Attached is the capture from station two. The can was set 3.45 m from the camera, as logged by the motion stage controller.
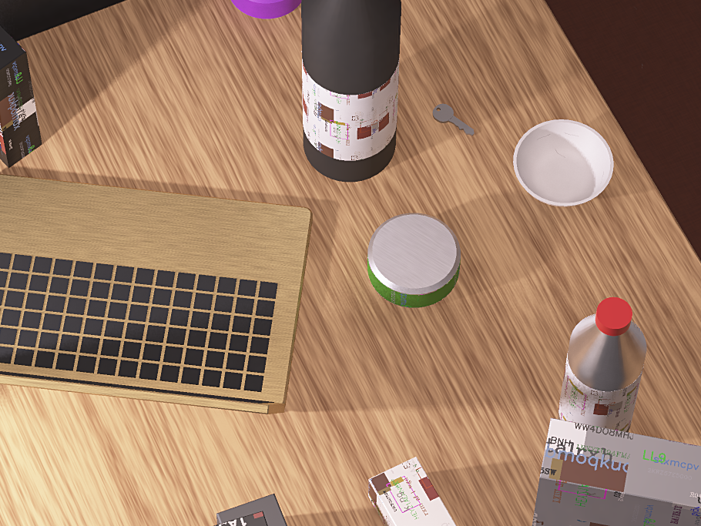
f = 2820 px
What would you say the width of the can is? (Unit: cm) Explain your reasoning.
Distance from the camera = 345.0 cm (as stated)
Opposite edges: (367, 260), (460, 260)
Size in pixels = 460 − 367 = 93 px
True size = distance from the camera × size in pixels / focal length = 345.0 × 93 / 2820 = 11.4 cm
